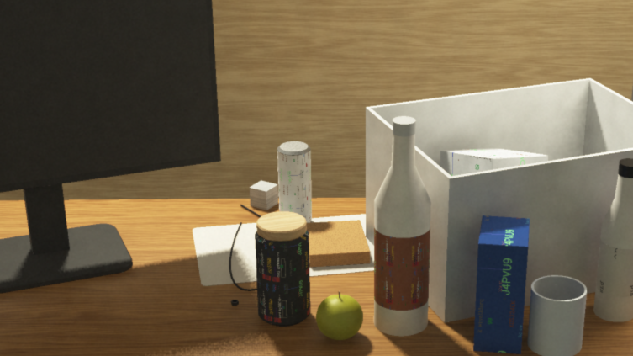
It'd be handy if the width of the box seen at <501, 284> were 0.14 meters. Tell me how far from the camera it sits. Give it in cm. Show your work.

Real size ≈ 6.3 cm
Opposite edges: (476, 283), (524, 286)
Apparent size = sqrt((524 - 476)^2 + (286 - 283)^2) = 48 px
Focal length ≈ 1190 px
Distance from the camera = focal length * real size / apparent size = 1190 * 6.3 / 48 = 156.2 cm
